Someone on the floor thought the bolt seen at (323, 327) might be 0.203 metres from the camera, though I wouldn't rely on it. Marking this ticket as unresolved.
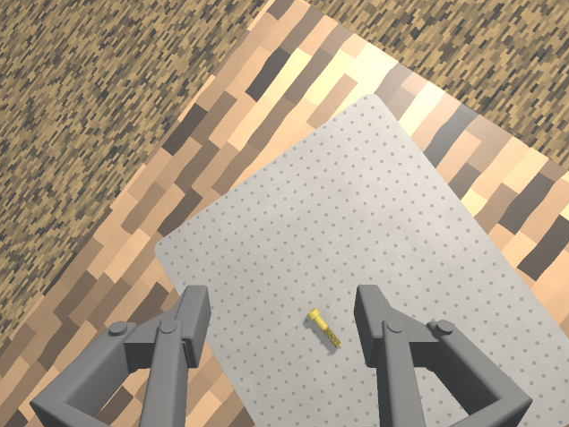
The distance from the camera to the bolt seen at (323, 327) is 0.329 metres.
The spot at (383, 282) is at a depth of 0.333 metres.
